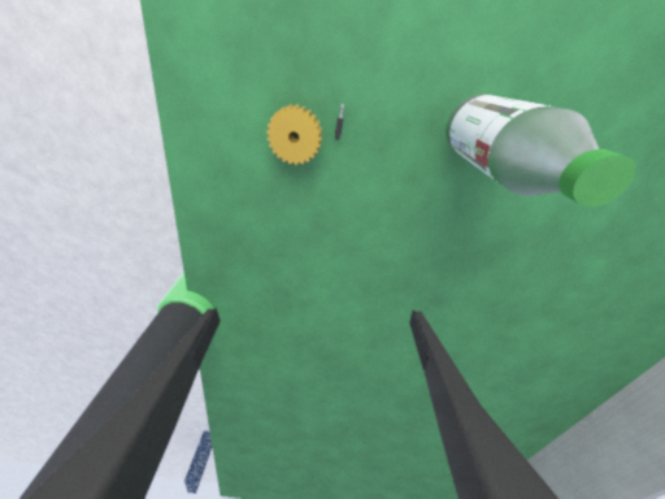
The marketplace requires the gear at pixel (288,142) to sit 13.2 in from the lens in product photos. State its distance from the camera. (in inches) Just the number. 12
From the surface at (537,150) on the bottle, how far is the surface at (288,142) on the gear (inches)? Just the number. 8.9
